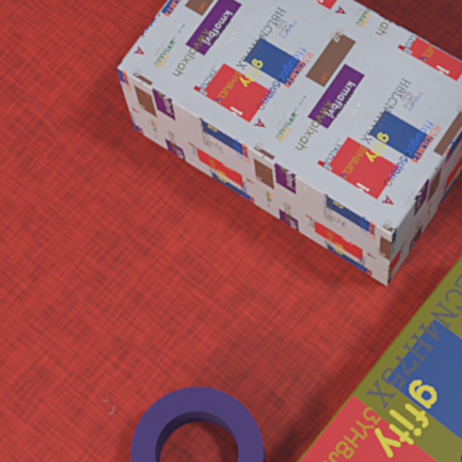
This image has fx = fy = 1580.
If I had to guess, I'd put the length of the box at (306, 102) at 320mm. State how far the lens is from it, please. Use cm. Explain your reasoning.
True span ≈ 13.6 cm
Edge pixels: (161, 9), (450, 188)
Apparent span = sqrt((450 - 161)^2 + (188 - 9)^2) = 340 px
Distance from the camera = focal length * true span / apparent span = 1580 * 13.6 / 340 = 63.2 cm
